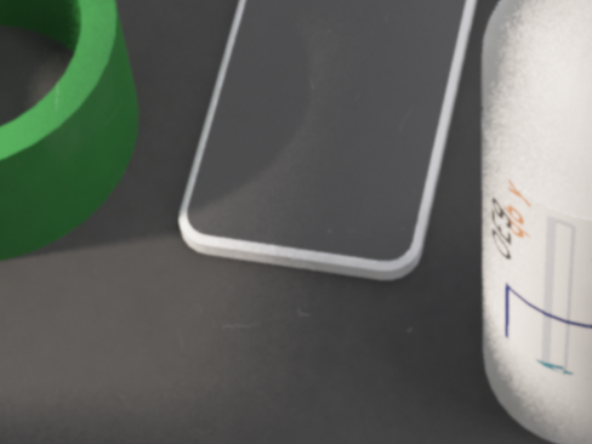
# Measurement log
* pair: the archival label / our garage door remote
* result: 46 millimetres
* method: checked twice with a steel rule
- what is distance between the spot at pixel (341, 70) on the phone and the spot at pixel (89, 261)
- 93 millimetres
